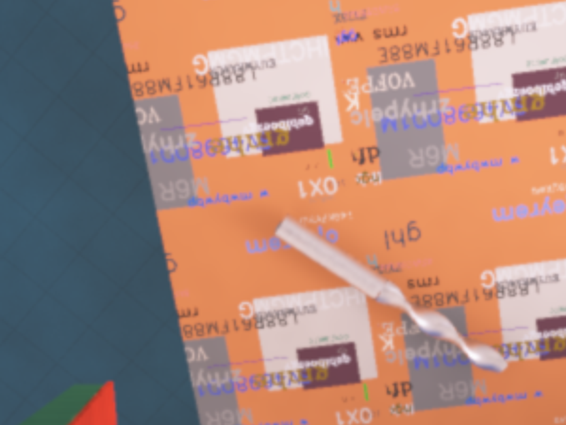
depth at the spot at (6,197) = 27 cm.
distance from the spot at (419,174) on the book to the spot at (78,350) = 15 cm.
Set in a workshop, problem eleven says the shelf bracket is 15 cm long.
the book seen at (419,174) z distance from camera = 22 cm.
